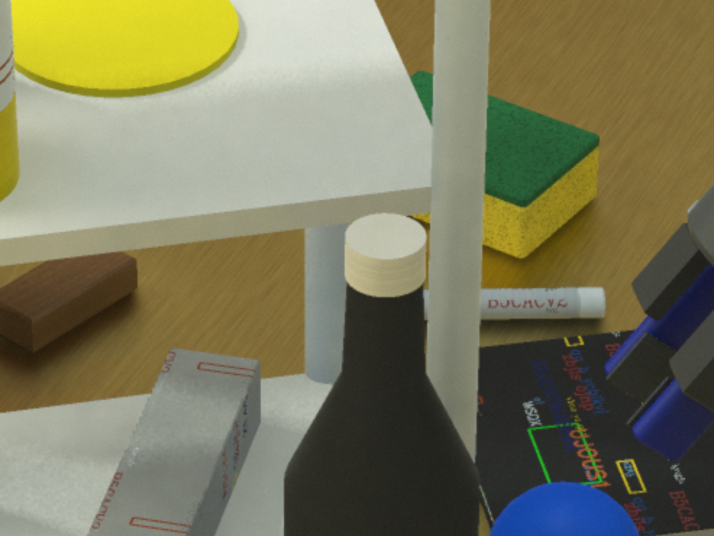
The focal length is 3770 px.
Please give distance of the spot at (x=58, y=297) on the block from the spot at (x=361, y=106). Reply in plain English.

The segment joining the spot at (x=58, y=297) on the block and the spot at (x=361, y=106) has a length of 36 centimetres.

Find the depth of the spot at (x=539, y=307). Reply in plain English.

In camera coordinates, the spot at (x=539, y=307) has a depth of 185 centimetres.

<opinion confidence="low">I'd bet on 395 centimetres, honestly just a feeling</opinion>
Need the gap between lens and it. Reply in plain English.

Seen from the camera, the spot at (x=539, y=307) lies at a depth of 185 centimetres.

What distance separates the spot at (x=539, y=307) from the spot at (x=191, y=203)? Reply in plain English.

Straight-line distance, the spot at (x=539, y=307) to the spot at (x=191, y=203): 42 centimetres.

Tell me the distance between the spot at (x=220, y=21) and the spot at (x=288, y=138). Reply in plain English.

The Euclidean distance from the spot at (x=220, y=21) to the spot at (x=288, y=138) measures 9 centimetres.

